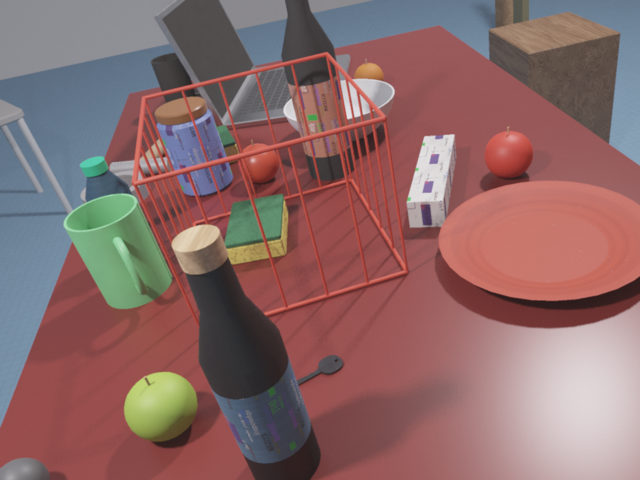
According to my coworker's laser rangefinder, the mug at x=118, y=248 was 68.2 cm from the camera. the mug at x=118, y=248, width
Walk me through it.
Depth = 68.2 cm (from the question)
Edges: (88, 267), (152, 234)
Apparent span = √((152 − 88)² + (267 − 234)²) = 72 px
Focal length ≈ 580 px
Physical span = depth × apparent span ÷ focal length = 68.2 × 72 ÷ 580 = 8.5 cm
